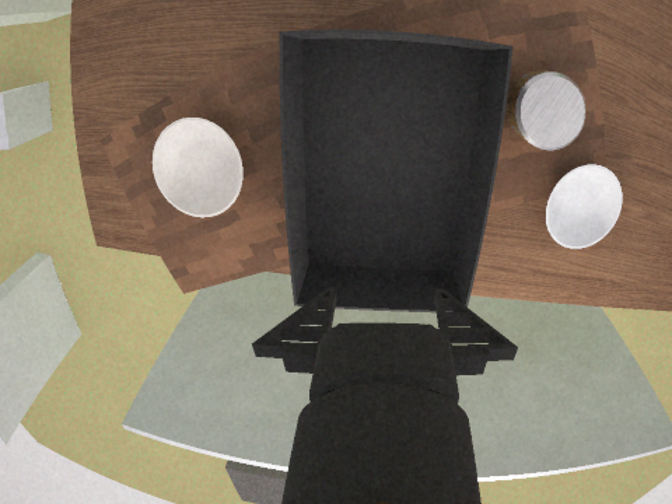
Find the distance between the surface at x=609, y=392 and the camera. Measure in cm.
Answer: 68.6 cm.
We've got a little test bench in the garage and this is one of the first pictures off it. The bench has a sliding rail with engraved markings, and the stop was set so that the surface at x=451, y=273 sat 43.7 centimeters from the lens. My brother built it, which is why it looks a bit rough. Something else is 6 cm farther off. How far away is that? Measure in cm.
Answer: 49.7 cm.
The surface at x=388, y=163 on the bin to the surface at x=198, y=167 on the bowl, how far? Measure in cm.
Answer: 22.8 cm.
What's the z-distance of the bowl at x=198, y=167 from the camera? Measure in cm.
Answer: 40.8 cm.
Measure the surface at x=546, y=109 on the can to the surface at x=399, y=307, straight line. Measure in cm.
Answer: 26.3 cm.
